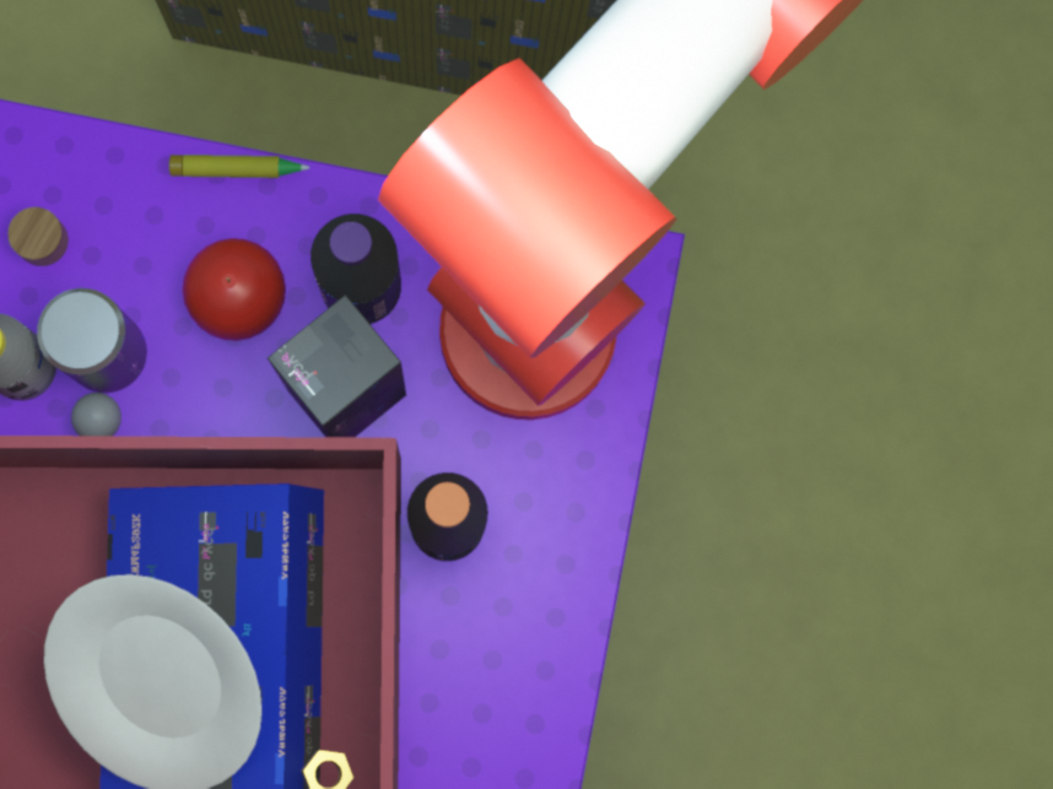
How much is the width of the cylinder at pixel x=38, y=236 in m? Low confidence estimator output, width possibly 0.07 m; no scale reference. 0.05 m
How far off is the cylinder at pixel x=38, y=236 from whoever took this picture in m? 1.61 m
